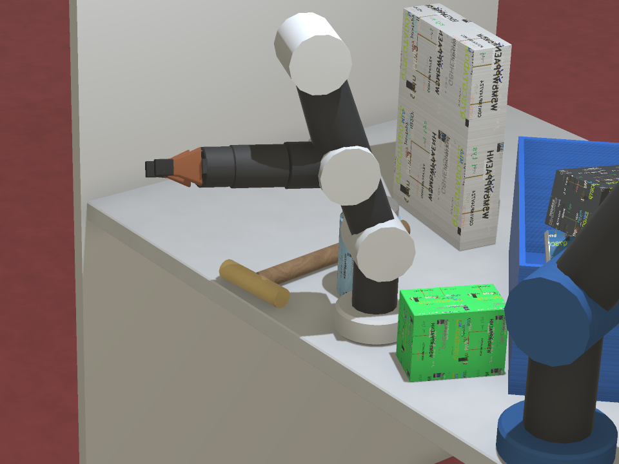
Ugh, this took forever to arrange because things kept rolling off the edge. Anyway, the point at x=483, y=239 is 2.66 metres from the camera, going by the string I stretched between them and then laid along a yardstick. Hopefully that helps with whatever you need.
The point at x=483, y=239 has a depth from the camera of 2.66 metres.
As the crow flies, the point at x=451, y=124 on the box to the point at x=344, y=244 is 0.27 metres.
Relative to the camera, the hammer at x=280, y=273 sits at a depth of 2.52 metres.
